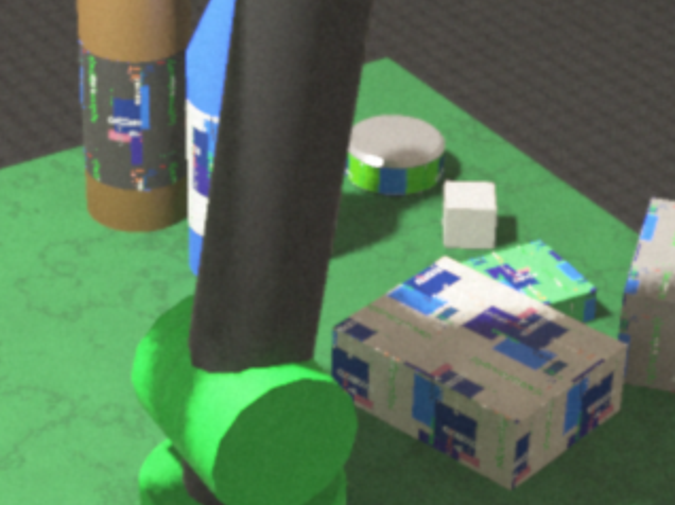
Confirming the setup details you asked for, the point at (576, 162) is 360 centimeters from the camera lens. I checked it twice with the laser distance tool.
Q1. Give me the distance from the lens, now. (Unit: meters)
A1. 3.6

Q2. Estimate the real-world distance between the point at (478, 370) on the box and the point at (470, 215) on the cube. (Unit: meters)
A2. 0.27

